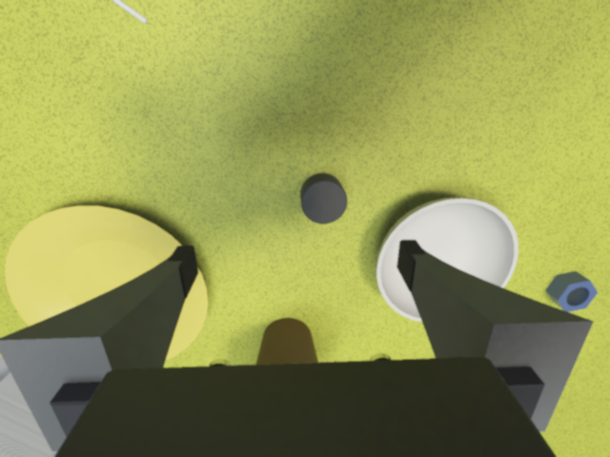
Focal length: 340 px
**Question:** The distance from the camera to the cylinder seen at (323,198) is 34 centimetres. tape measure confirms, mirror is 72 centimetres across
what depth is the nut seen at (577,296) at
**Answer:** about 43 centimetres

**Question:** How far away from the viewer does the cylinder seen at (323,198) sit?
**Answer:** 34 centimetres

